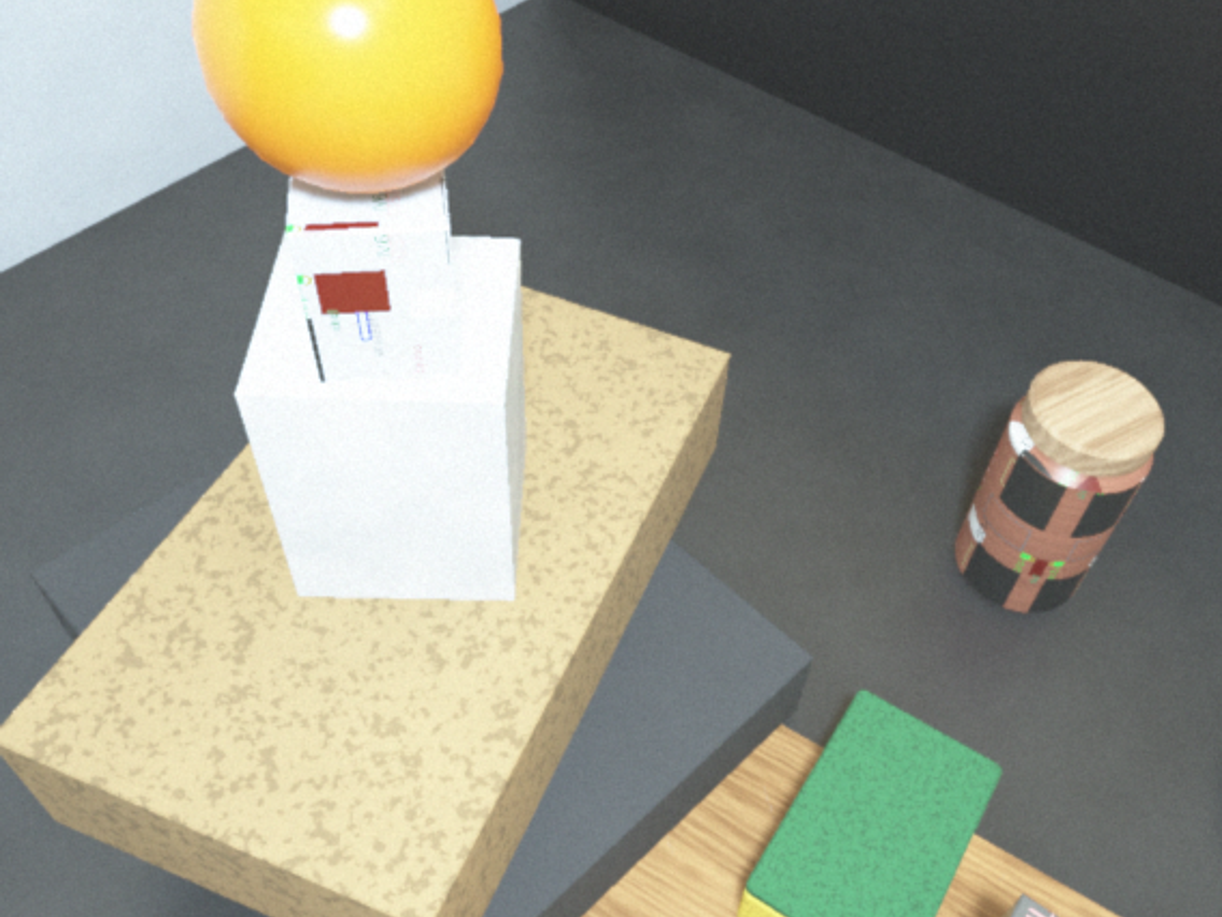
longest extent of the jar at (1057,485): 5 in
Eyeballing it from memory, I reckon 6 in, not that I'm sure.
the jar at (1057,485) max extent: 5 in
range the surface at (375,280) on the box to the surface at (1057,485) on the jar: 12 in
